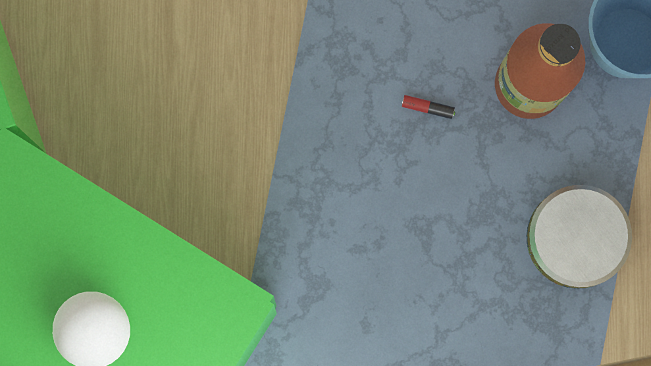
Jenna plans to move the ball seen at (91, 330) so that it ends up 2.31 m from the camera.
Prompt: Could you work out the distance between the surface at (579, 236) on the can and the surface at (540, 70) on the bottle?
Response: 0.19 m

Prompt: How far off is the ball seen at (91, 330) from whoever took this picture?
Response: 1.67 m

